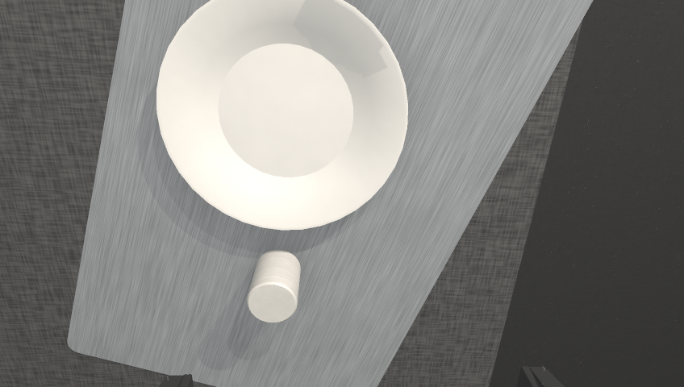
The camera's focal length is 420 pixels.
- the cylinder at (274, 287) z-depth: 35 centimetres.
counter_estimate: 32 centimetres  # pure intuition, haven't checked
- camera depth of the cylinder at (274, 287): 35 centimetres.
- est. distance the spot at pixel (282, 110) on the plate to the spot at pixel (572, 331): 151 centimetres.
